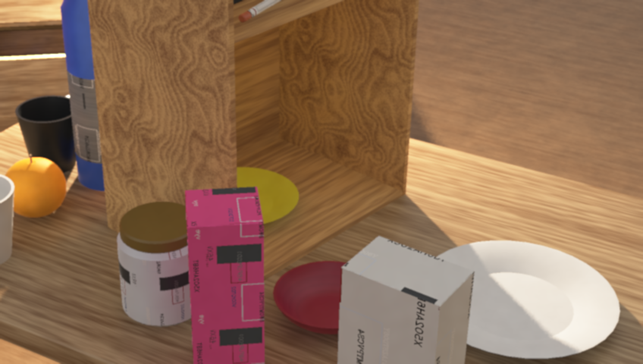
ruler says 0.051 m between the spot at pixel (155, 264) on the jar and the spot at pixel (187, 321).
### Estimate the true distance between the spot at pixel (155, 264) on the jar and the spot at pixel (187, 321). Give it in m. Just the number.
0.051

